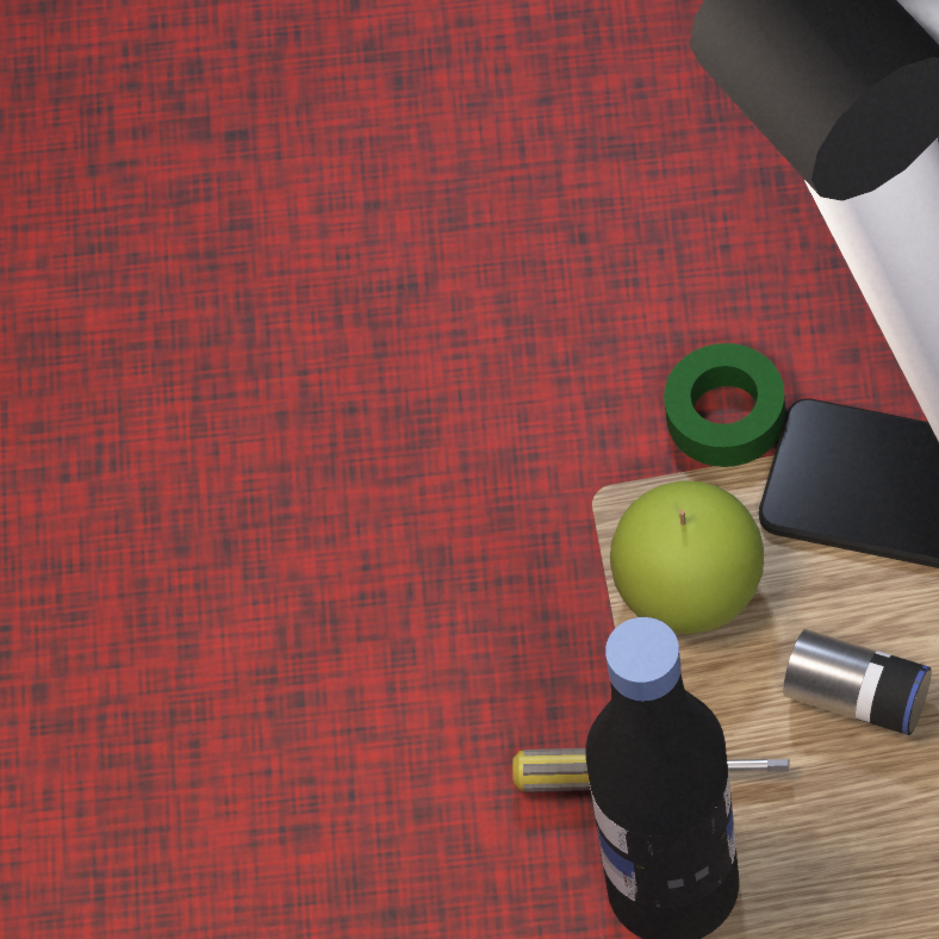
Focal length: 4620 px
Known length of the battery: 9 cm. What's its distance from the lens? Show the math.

True size = 9.0 cm (from the question)
Edges: (789, 660), (924, 702)
Apparent size = √((924 − 789)² + (702 − 660)²) = 141 px
Distance = focal length × true size ÷ apparent size = 4620 × 9.0 ÷ 141 = 294.9 cm
